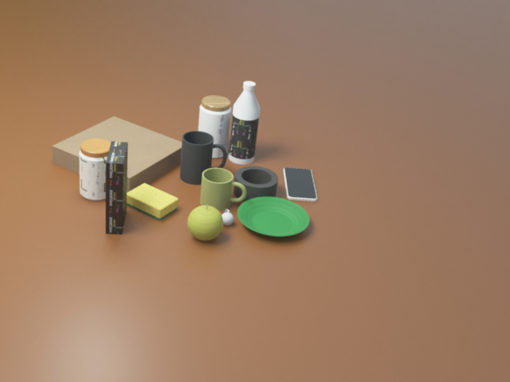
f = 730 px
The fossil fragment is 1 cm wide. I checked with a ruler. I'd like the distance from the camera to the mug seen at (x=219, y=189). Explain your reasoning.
Real size ≈ 10.5 cm
Opposite edges: (201, 188), (246, 191)
Size in pixels = √((246 − 201)² + (191 − 188)²) = 45 px
Depth = focal length × real size / size in pixels = 730 × 10.5 / 45 = 170.3 cm
